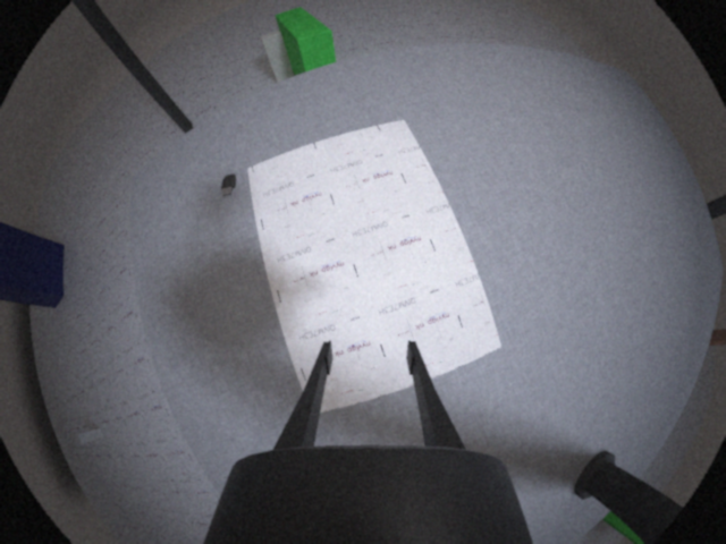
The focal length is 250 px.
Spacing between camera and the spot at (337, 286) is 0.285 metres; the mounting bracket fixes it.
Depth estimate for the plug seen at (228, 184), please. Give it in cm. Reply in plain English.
Depth: 30.6cm.
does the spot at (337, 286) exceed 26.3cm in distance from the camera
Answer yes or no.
yes
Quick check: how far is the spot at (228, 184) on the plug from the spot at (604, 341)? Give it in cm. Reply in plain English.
I get 63.9cm.
